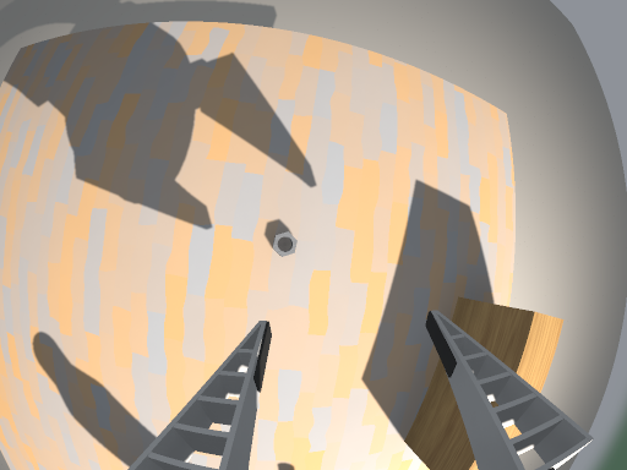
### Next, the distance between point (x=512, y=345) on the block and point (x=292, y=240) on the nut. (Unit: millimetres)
150 mm

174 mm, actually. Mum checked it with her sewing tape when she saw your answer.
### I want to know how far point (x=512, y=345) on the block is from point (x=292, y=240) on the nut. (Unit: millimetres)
174 mm

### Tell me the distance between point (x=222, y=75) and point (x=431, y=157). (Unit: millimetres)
190 mm

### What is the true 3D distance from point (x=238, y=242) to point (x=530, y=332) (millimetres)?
212 mm

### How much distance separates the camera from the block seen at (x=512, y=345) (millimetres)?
141 mm

